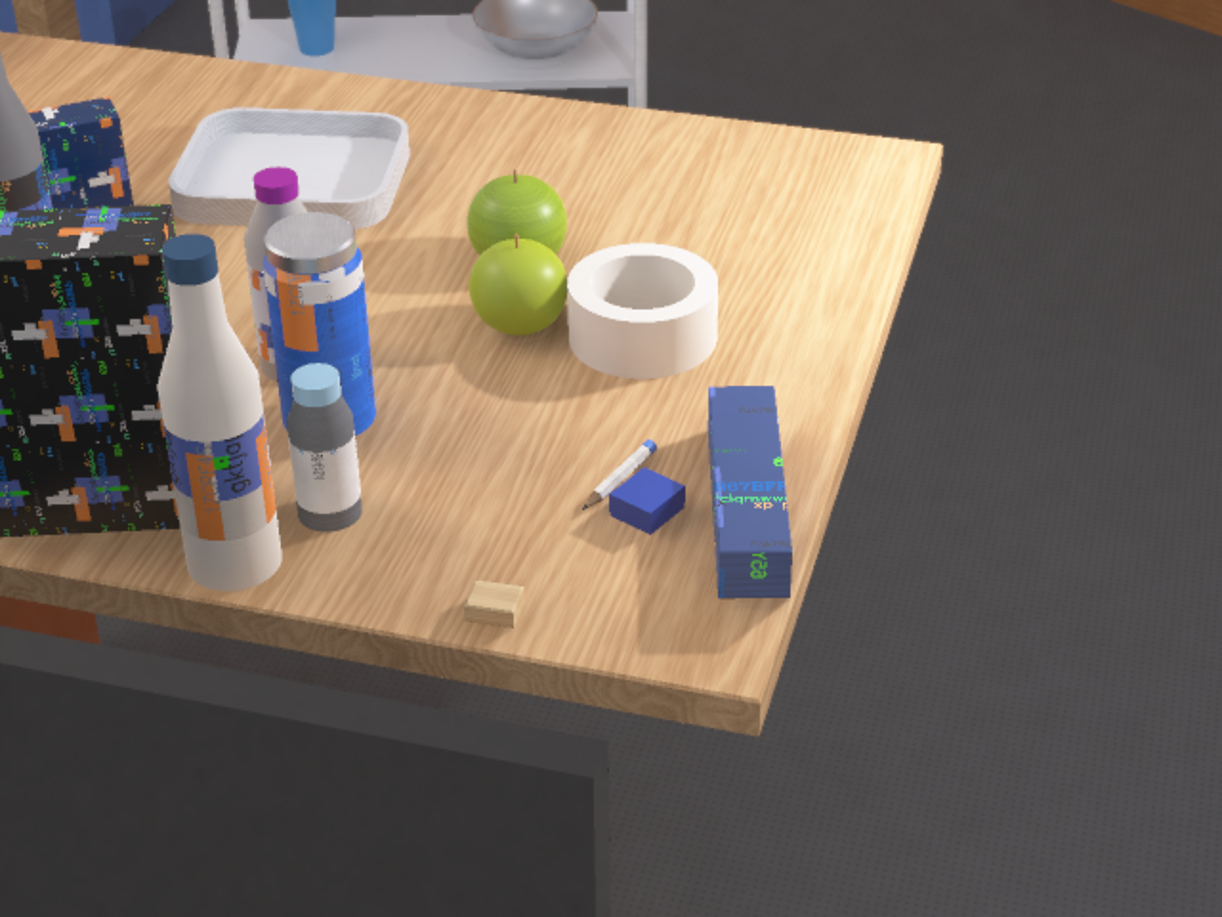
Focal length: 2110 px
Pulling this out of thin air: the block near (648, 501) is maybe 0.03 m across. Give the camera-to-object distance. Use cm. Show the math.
Real size ≈ 4.0 cm
Endpoints: (619, 487), (674, 513)
Size in pixels = √((674 - 619)² + (513 - 487)²) = 61 px
Distance from the camera = focal length · real size / size in pixels = 2110 · 4.0 / 61 = 138.4 cm
